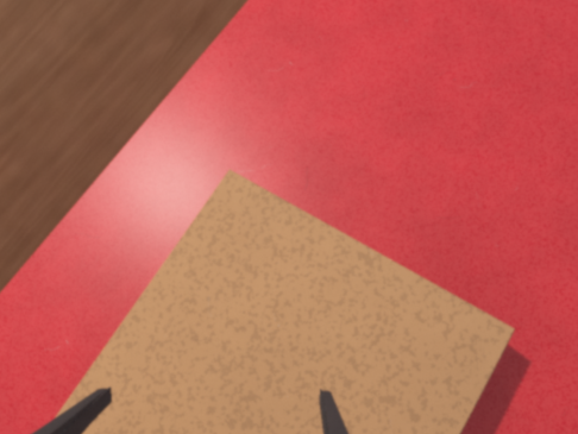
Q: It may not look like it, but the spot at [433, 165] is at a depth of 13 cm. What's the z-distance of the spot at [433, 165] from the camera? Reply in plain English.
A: From what you told me, 13 cm.
